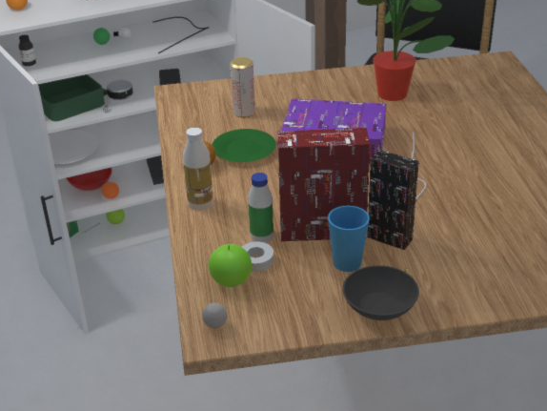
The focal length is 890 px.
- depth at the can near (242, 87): 2.04 m
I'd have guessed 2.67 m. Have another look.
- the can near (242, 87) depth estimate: 2.04 m
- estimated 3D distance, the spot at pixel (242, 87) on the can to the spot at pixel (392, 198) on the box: 0.58 m
